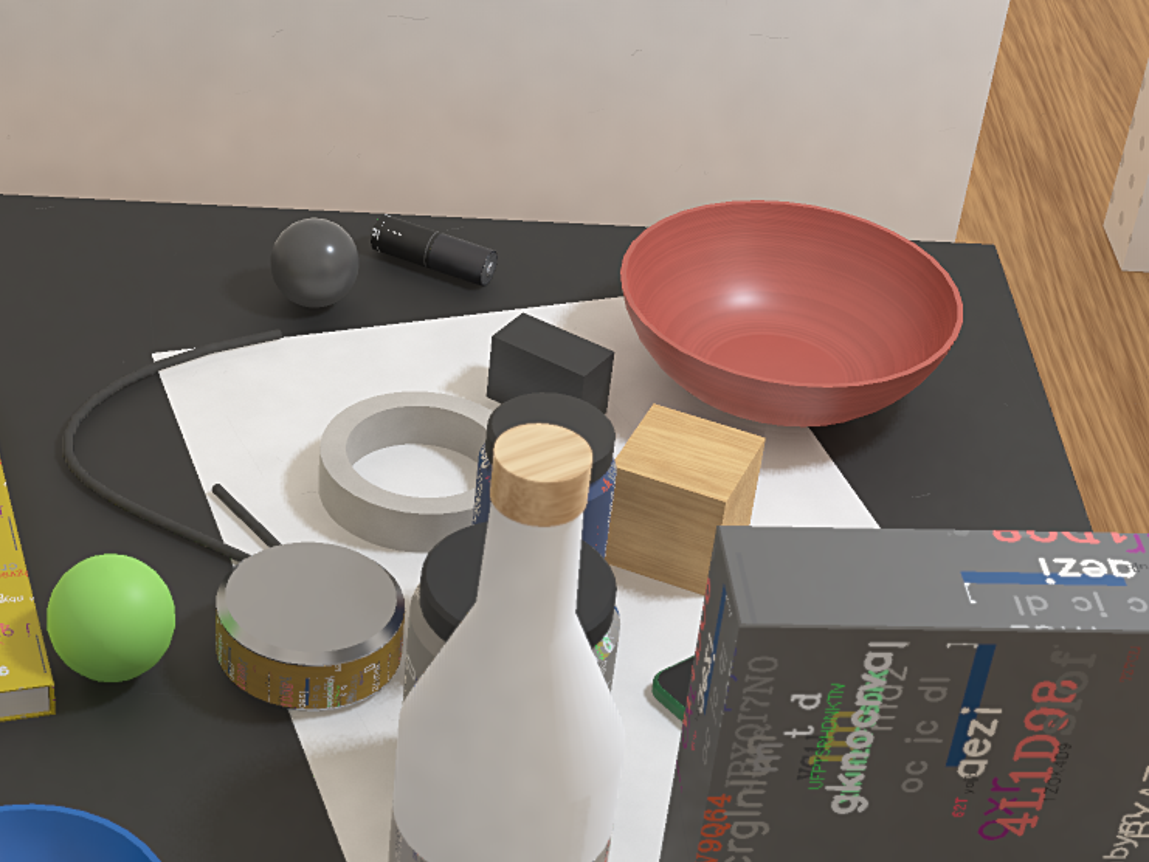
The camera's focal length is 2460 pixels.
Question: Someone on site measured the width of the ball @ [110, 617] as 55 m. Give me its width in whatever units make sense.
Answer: That 55 m doesn't fit this picture. I'd estimate 55mm.

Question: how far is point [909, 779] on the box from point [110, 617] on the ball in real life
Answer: Around 361mm

